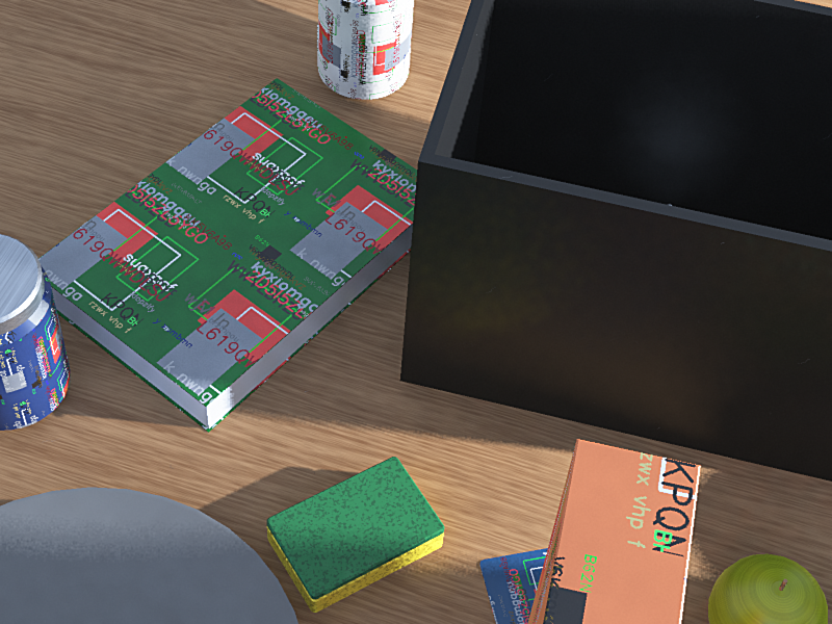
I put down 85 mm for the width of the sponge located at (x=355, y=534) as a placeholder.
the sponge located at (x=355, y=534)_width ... 65 mm
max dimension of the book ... 248 mm
